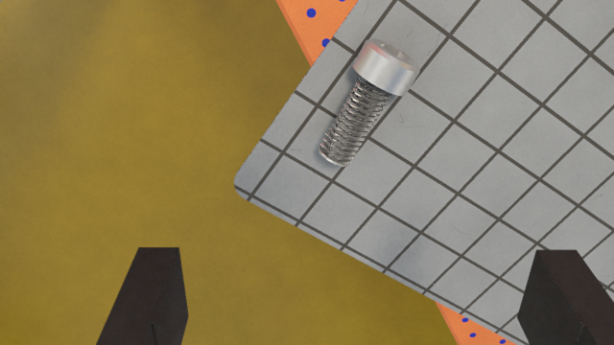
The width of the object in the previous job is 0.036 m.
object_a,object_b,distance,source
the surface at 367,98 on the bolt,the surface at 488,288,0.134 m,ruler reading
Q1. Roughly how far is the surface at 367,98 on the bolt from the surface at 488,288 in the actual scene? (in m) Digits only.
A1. 0.134

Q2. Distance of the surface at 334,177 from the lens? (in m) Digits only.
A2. 0.236

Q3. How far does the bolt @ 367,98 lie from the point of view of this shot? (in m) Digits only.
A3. 0.2

